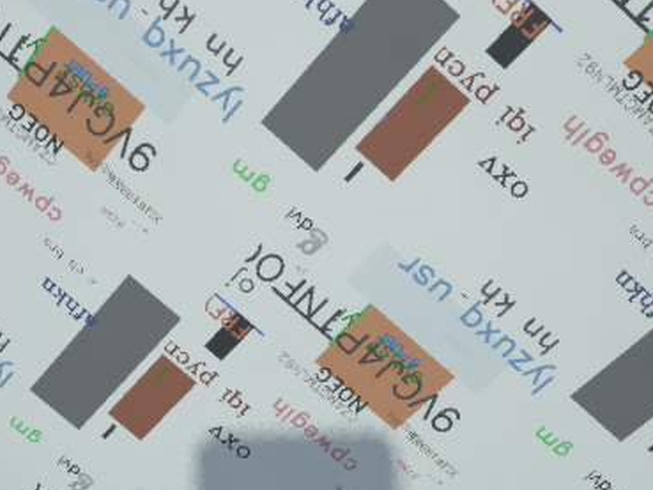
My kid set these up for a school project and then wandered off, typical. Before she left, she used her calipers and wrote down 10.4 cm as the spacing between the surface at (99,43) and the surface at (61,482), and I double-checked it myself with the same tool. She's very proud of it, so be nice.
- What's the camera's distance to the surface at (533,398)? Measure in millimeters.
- 197 millimeters
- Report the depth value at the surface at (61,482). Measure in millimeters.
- 219 millimeters
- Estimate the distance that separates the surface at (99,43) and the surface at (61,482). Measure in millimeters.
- 104 millimeters
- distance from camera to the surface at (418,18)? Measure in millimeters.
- 175 millimeters
